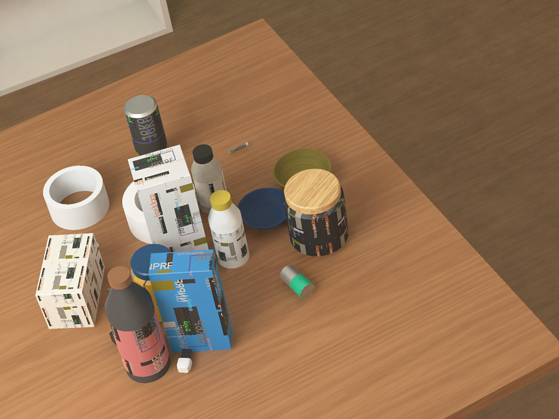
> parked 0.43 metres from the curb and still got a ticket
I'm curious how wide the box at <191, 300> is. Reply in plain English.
The true width of the box at <191, 300> is 0.09 metres.
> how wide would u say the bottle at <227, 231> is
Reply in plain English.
Edge to edge, the bottle at <227, 231> spans 0.05 metres.
